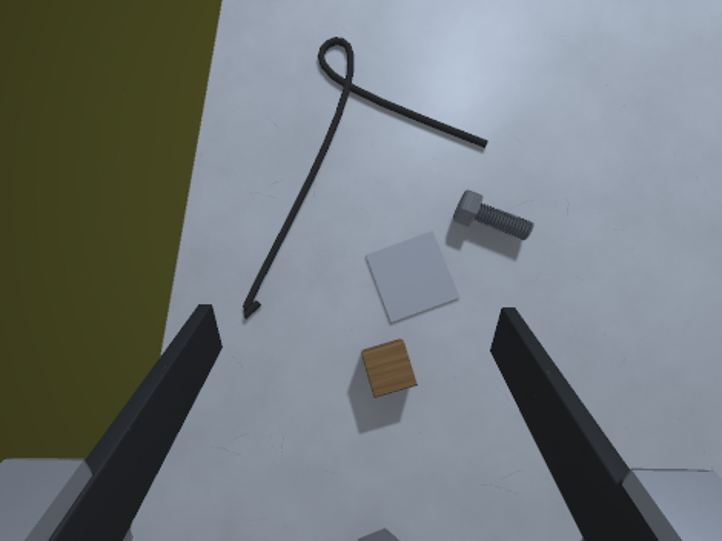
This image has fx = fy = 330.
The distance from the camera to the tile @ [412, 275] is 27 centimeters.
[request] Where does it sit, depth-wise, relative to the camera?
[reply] 27 centimeters.
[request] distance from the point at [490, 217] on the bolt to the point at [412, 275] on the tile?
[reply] 7.4 centimeters.
